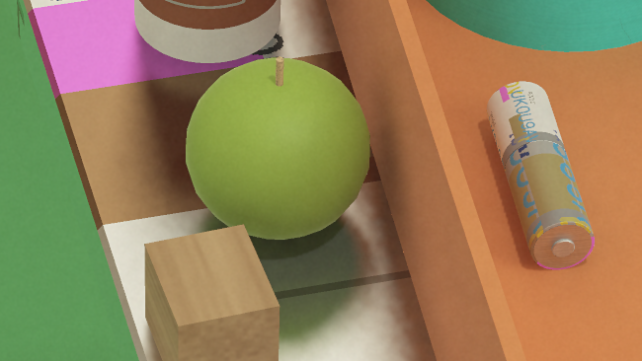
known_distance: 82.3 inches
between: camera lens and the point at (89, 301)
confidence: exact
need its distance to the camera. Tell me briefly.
It's 82.3 inches away.

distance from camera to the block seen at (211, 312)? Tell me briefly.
36.8 inches from the camera.

